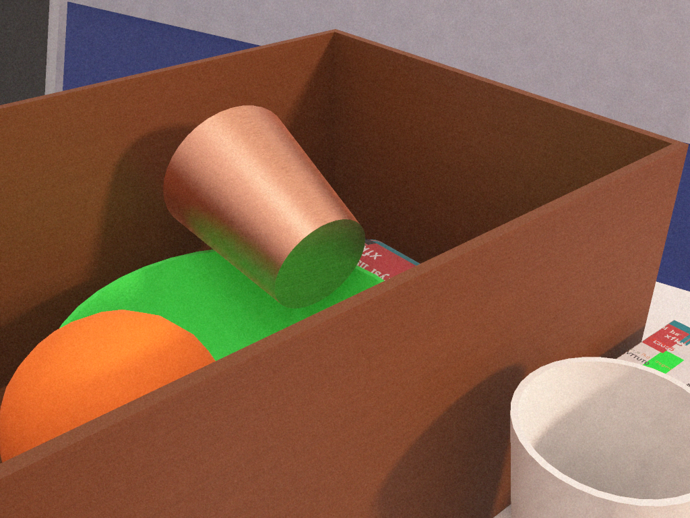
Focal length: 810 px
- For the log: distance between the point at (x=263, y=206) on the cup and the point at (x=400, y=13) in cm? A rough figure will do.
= 267
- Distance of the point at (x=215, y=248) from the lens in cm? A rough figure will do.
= 45
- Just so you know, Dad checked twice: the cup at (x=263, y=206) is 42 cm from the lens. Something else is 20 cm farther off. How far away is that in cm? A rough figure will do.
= 62
